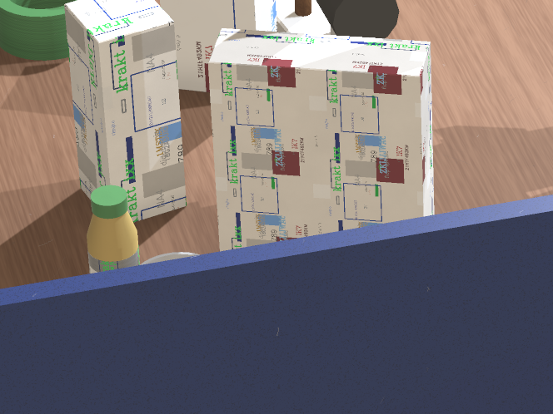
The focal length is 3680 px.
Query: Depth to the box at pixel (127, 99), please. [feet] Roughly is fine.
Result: roughly 10 feet
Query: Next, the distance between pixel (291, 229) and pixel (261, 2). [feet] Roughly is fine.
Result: roughly 1 foot
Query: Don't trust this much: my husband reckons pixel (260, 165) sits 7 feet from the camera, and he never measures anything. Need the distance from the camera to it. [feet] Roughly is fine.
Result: roughly 10 feet
